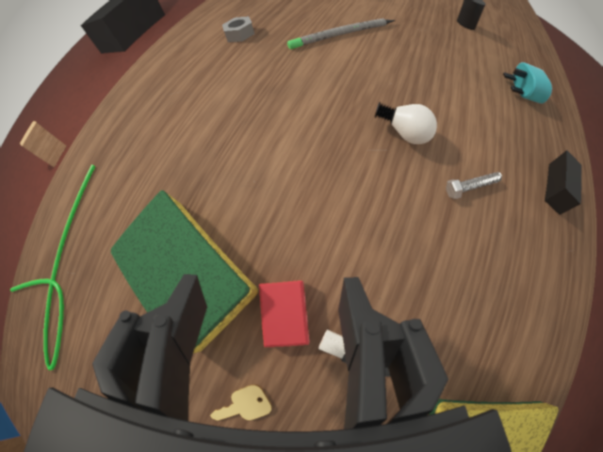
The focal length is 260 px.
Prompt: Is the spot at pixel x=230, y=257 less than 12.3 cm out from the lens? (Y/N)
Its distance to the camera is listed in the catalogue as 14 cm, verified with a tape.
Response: N

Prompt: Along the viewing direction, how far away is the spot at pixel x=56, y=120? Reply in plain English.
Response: The spot at pixel x=56, y=120 has a depth from the camera of 128.7 cm.

